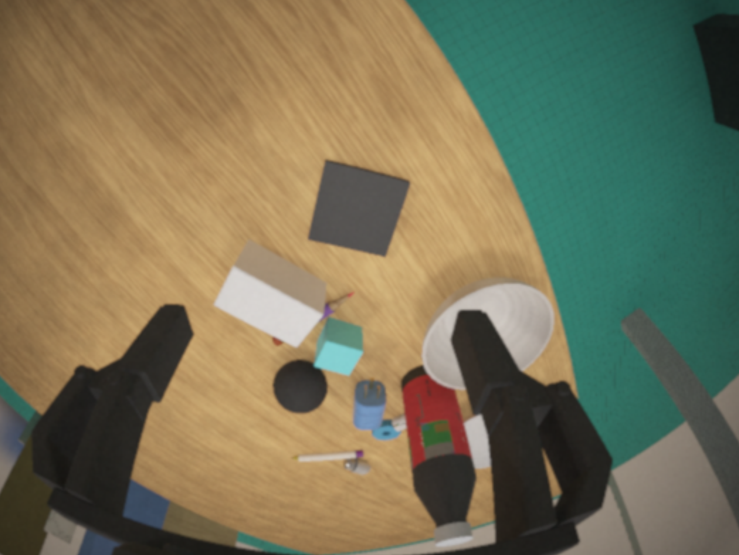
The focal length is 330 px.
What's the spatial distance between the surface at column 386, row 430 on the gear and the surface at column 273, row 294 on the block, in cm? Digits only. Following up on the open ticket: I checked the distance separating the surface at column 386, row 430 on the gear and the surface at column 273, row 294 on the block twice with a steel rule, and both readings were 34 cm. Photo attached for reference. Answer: 34
